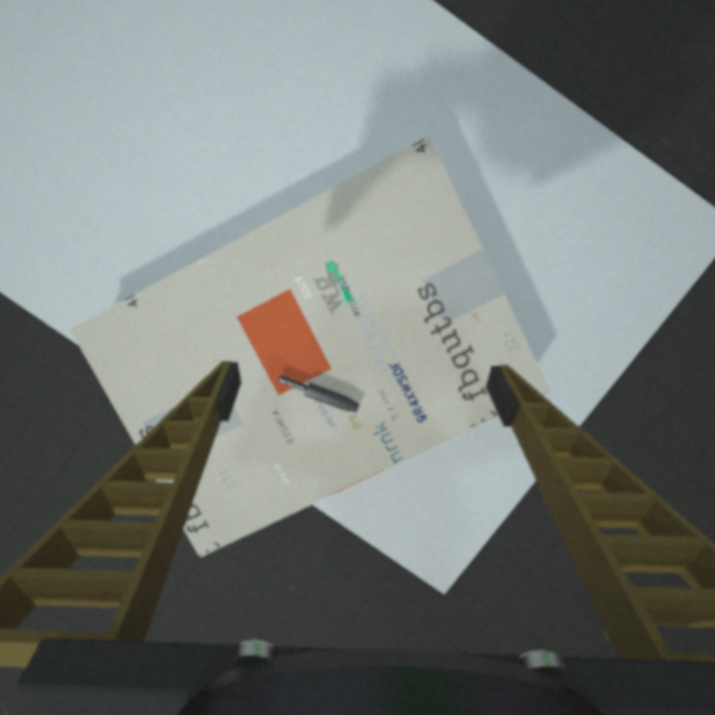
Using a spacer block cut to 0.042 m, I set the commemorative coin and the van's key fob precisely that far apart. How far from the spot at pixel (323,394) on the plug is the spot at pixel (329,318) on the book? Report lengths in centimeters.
The distance is about 3.6 cm.
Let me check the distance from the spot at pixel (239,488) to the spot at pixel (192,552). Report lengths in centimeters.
About 7.2 cm.
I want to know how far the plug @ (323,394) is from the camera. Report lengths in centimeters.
It's 18 cm away.
